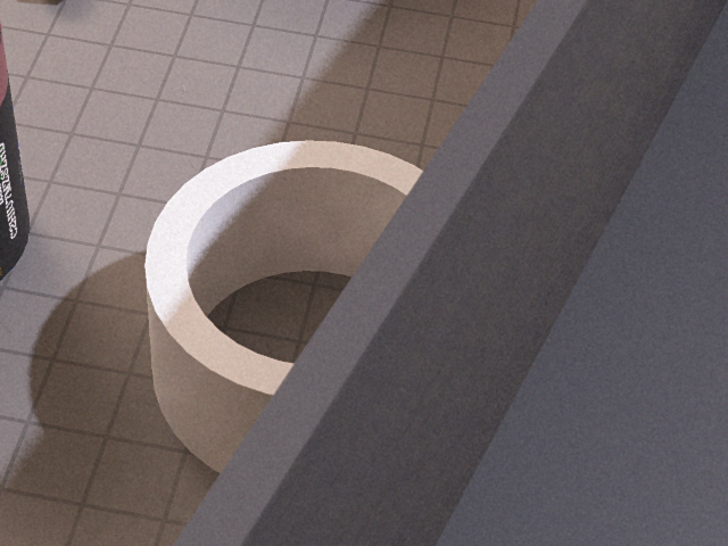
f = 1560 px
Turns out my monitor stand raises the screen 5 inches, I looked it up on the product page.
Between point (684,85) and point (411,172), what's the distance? ~6 inches
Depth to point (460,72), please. Point (460,72) sits about 23 inches away.
